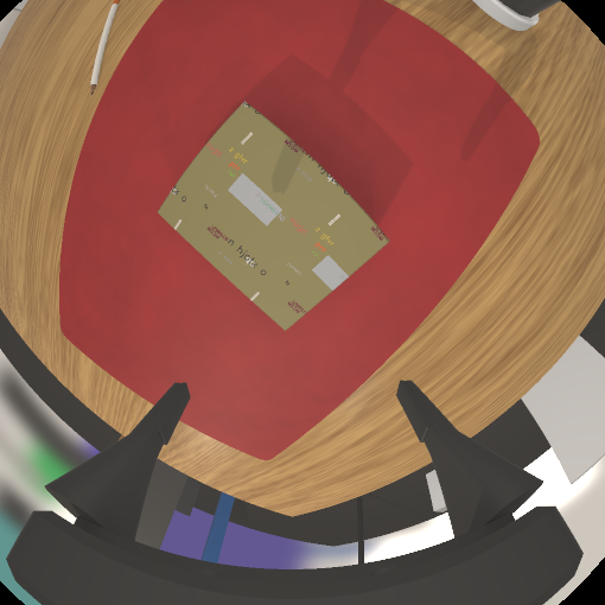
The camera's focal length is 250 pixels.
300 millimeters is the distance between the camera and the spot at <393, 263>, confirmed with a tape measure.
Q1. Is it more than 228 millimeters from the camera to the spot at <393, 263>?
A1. yes

